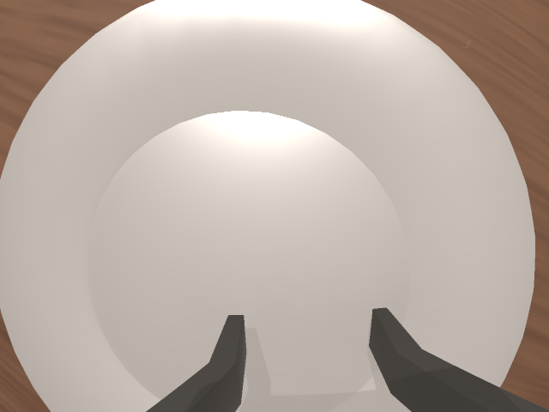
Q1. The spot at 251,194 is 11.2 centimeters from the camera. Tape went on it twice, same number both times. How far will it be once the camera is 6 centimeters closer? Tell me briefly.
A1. That comes to 5.2 centimeters.

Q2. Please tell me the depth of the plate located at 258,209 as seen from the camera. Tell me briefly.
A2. 11.2 centimeters.

